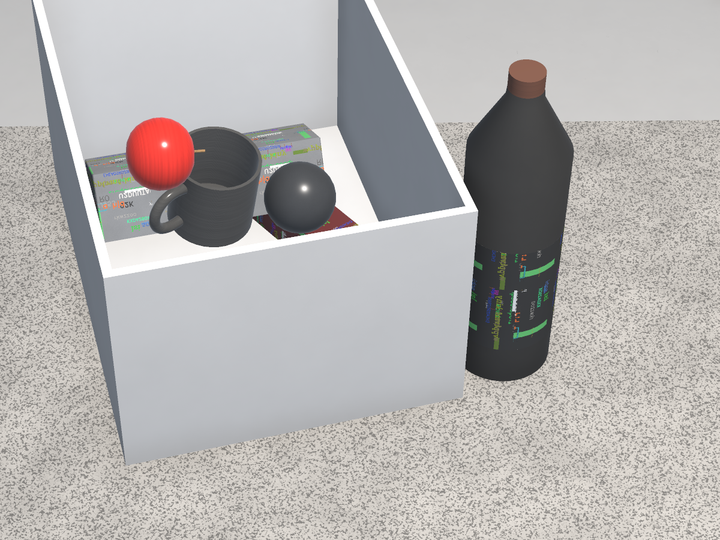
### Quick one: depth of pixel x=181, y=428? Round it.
146cm.

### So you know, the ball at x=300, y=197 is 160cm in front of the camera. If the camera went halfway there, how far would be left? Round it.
80cm.

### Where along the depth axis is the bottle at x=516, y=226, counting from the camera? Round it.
144cm.

